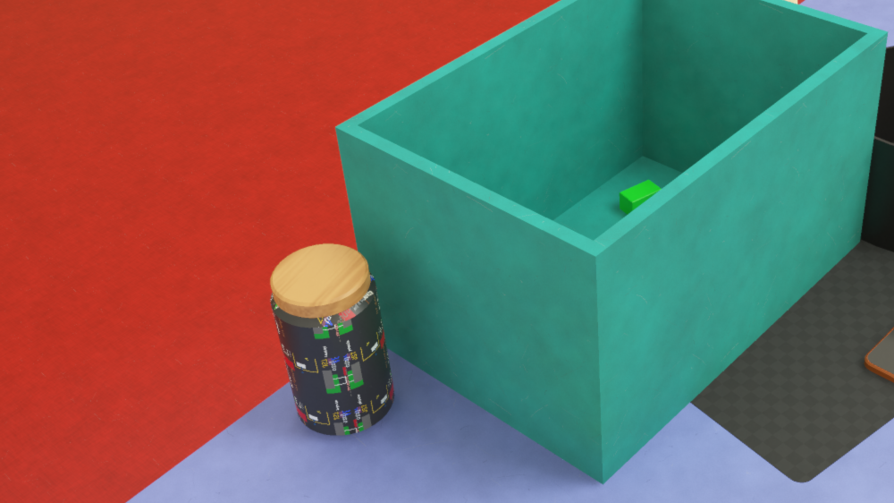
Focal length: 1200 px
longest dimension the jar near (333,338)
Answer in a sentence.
It's 153 millimeters long.
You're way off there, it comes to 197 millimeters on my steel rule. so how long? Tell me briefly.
197 millimeters.
